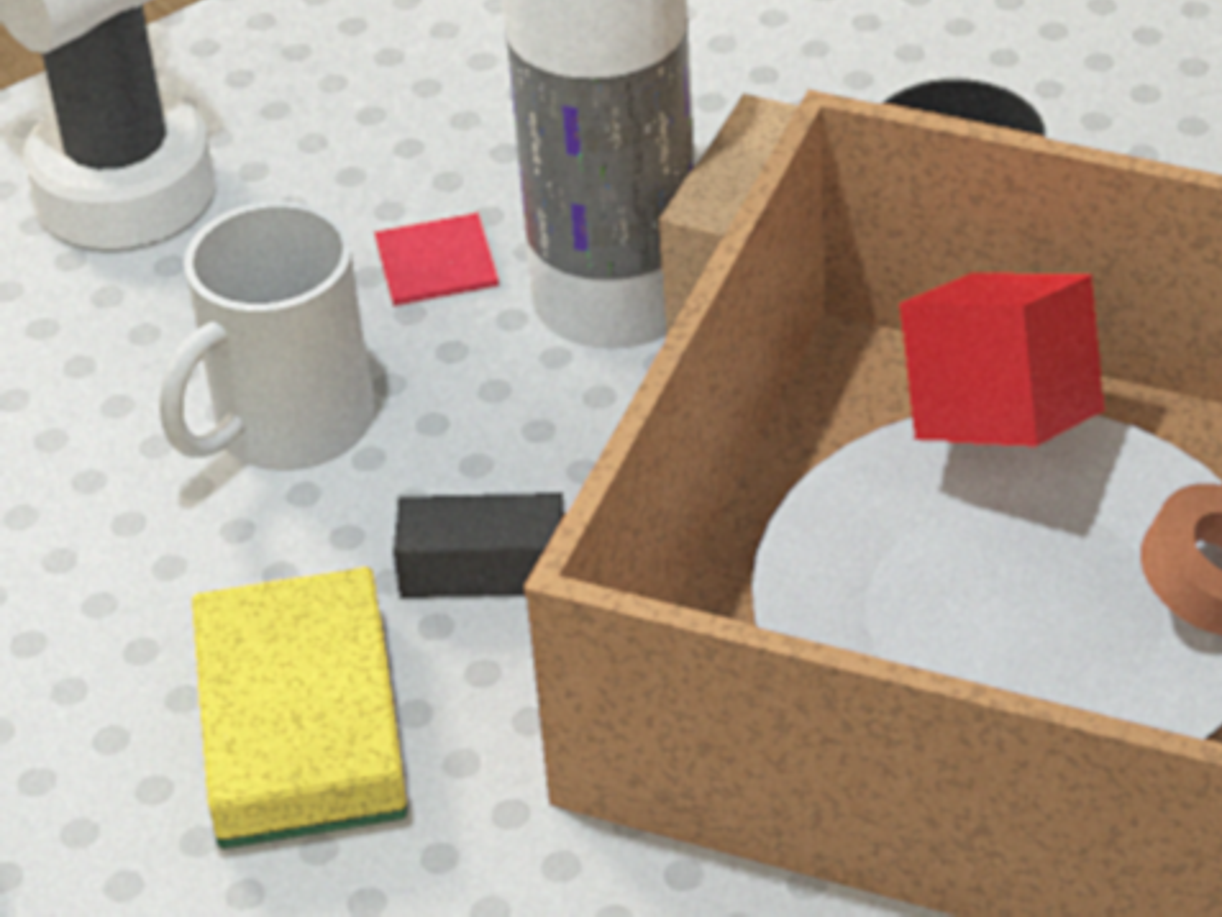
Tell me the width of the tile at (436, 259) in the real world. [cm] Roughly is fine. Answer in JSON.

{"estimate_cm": 5}

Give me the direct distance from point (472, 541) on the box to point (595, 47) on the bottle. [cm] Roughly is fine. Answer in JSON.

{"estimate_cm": 20}

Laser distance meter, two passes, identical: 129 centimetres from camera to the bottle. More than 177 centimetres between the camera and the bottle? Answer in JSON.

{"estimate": false}

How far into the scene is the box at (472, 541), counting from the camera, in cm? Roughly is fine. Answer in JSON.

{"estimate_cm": 127}

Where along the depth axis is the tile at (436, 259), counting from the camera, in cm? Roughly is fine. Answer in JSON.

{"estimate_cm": 144}

